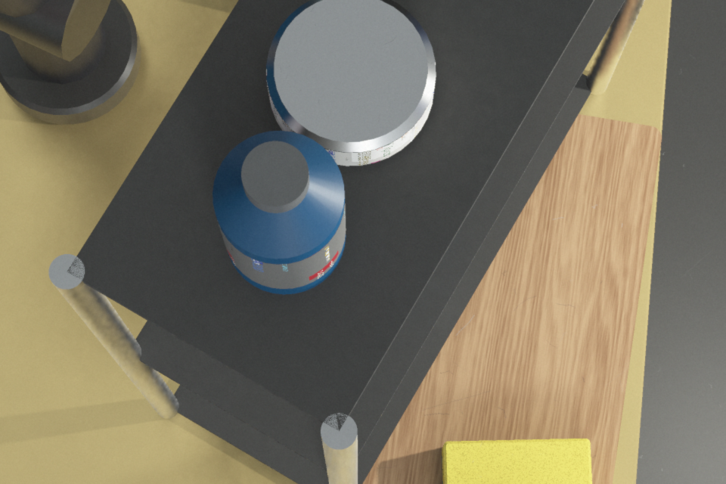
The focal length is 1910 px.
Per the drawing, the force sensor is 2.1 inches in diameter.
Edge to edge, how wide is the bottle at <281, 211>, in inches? 2.4 inches
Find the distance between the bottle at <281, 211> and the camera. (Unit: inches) 33.6 inches
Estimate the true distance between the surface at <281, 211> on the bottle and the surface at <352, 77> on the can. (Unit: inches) 4.8 inches
